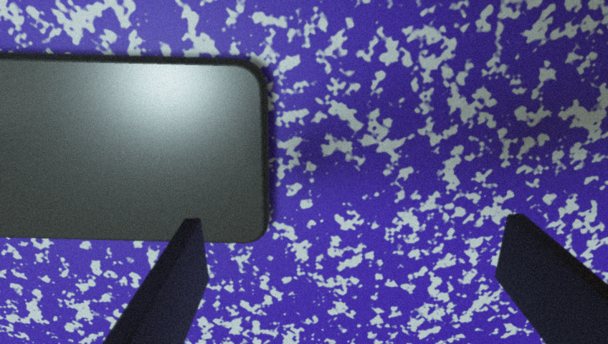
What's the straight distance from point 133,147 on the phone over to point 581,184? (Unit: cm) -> Around 16.5 cm.
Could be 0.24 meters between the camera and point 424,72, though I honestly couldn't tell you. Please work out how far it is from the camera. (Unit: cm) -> It's roughly 12.1 cm from the lens.
